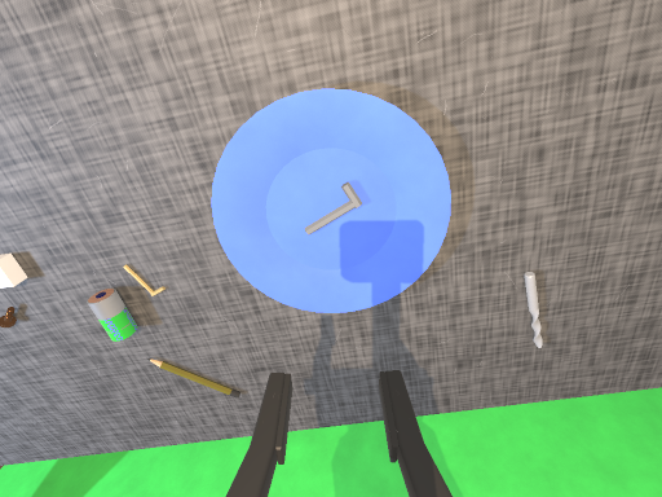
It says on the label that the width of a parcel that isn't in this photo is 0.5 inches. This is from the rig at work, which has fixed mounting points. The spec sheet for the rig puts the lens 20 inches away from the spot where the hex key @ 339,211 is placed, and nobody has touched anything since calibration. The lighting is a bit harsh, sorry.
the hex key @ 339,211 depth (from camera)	20 inches
